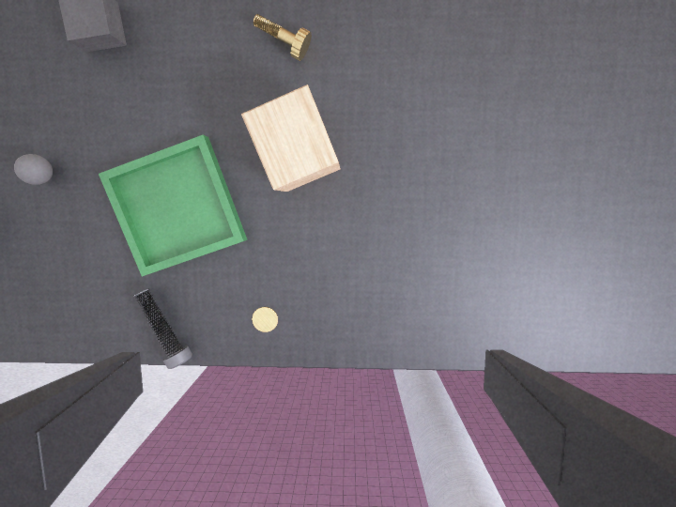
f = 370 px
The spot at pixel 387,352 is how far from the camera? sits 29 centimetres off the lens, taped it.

29 centimetres

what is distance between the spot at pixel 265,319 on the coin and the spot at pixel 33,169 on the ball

19.5 centimetres

